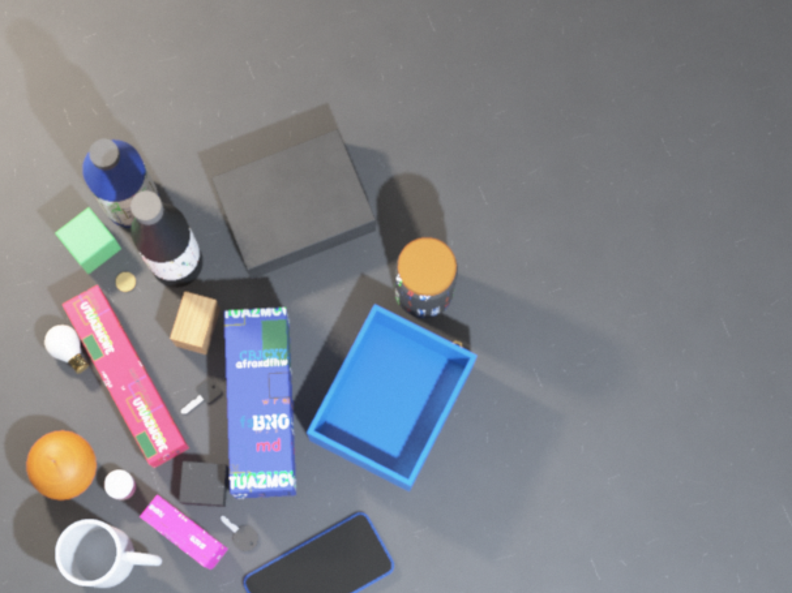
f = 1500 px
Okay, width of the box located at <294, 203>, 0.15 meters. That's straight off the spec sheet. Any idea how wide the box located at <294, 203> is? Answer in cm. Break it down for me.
True size = 15.0 cm, as given
Answer: 15.0 cm
